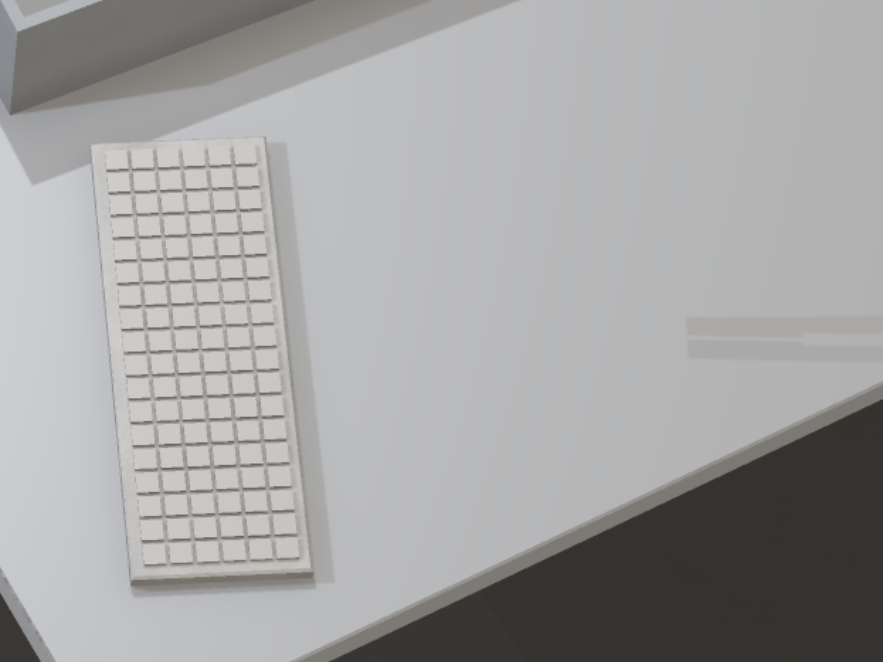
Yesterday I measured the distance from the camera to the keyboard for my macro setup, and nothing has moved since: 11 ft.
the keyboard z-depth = 11 ft
